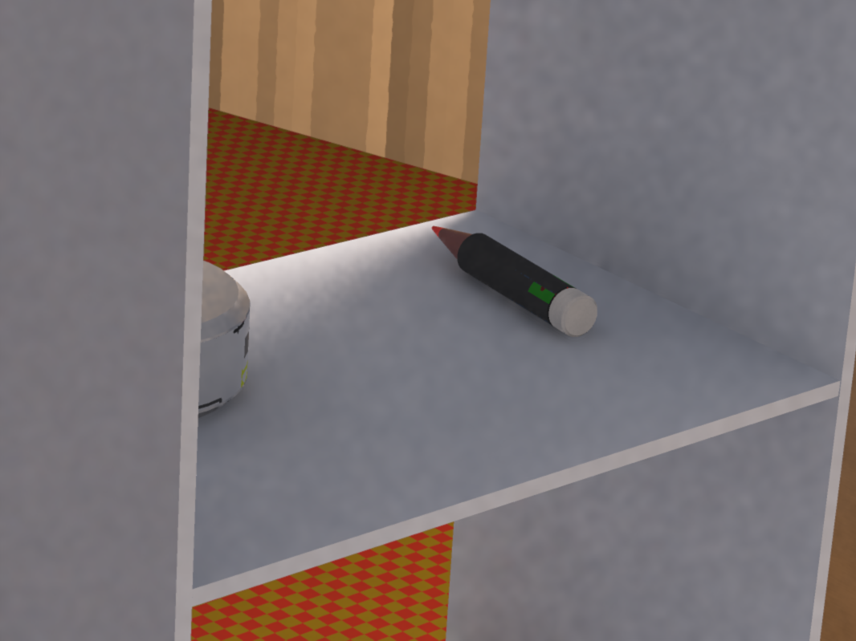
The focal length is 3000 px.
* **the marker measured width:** 16 mm
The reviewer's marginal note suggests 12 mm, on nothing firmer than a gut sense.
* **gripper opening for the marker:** 16 mm
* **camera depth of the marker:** 1120 mm
